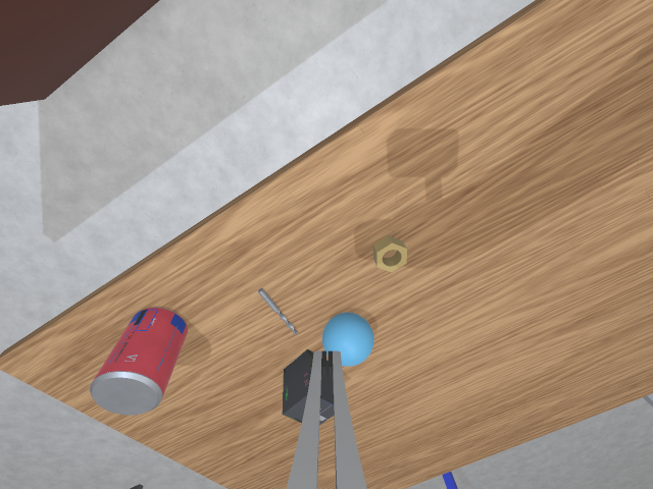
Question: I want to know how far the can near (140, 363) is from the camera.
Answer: 0.348 meters

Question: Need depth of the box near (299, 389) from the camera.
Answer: 0.448 meters

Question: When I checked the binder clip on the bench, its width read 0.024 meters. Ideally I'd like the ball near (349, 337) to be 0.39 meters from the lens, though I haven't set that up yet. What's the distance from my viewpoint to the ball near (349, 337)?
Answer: 0.406 meters

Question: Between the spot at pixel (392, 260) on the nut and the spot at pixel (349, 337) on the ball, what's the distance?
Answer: 0.115 meters

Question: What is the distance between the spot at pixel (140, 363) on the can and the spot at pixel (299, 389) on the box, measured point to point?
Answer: 0.209 meters

